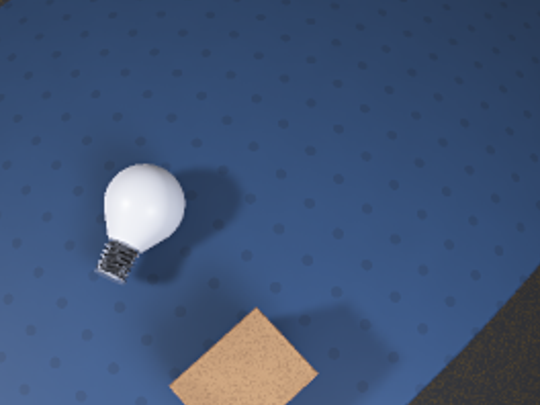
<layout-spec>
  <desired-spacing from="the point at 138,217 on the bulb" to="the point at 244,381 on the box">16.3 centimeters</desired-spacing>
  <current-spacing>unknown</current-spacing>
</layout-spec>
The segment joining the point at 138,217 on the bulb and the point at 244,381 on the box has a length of 13.3 centimeters.
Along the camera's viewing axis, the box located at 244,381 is 31.3 centimeters out.
